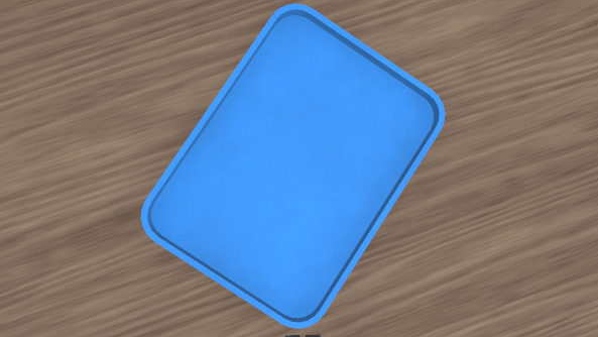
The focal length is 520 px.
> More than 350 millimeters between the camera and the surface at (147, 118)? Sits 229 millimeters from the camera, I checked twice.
no
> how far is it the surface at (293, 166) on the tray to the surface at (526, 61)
121 millimeters
